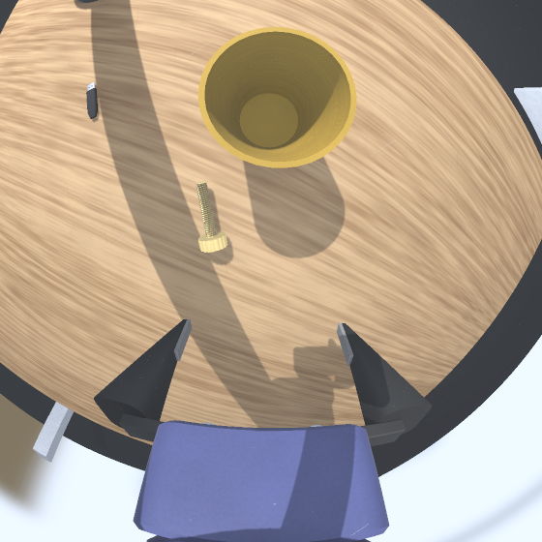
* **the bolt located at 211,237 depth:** 19.4 cm.
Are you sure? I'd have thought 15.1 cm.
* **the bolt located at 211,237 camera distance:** 19.4 cm.
